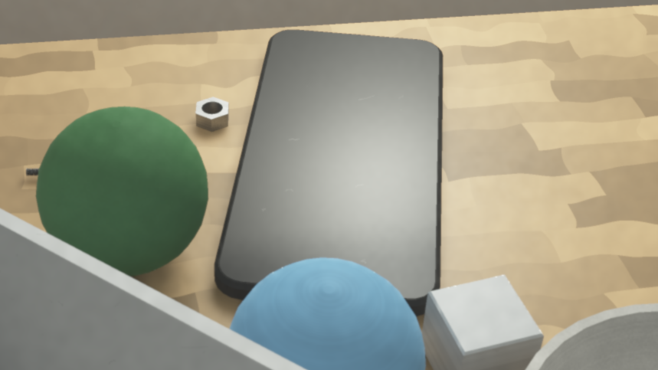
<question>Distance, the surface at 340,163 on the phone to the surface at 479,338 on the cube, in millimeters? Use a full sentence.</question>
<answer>The direct distance between the surface at 340,163 on the phone and the surface at 479,338 on the cube works out to 108 millimetres.</answer>
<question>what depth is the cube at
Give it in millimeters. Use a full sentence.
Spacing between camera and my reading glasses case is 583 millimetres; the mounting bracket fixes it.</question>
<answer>The distance from the camera to the cube is 309 millimetres.</answer>
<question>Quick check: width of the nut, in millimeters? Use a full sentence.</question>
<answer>The true width of the nut is 13 millimetres.</answer>
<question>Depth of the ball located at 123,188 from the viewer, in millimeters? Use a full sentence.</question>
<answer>The distance between the lens and the ball located at 123,188 is 325 millimetres.</answer>
